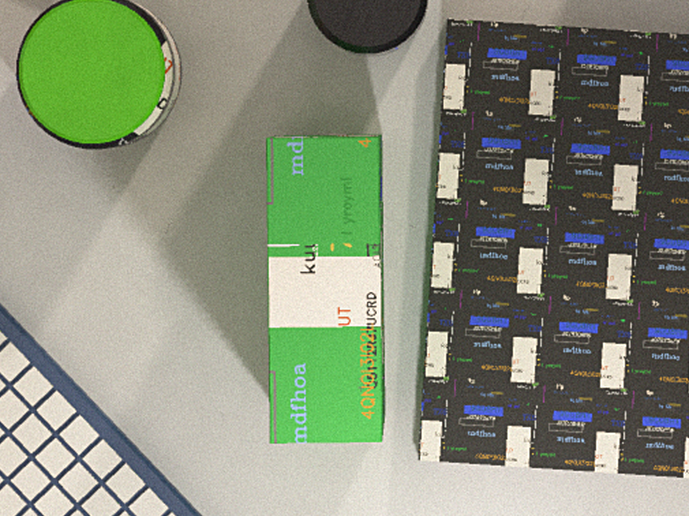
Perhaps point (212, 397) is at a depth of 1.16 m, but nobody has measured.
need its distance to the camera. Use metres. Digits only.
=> 2.28
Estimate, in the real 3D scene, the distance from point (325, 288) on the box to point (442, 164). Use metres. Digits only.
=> 0.19
